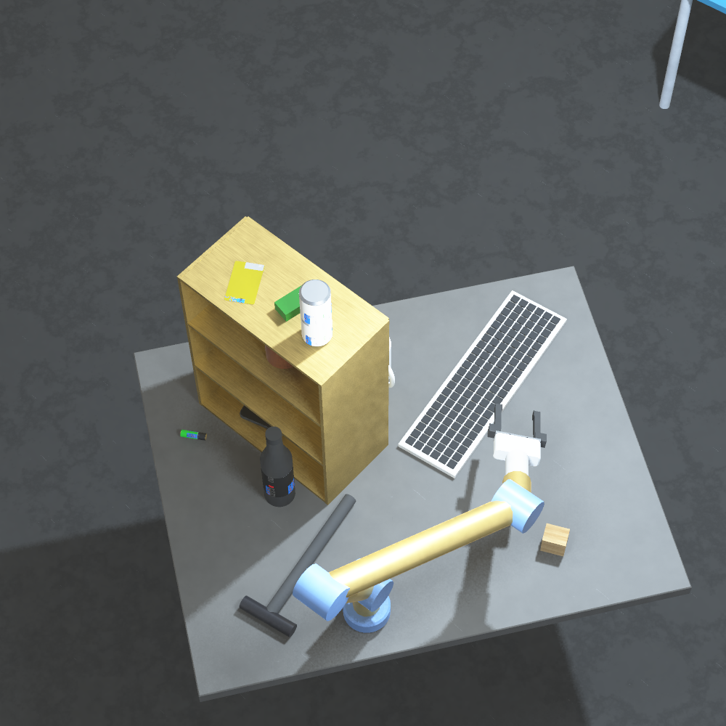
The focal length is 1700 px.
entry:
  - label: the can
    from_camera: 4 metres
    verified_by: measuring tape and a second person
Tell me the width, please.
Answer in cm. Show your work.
Distance = 400.0 cm (as stated)
Opposite edges: (300, 313), (331, 312)
Span in pixels = sqrt((331 - 300)^2 + (313 - 312)^2) = 31 px
Physical span = distance * span in pixels / focal length = 400.0 * 31 / 1700 = 7.3 cm
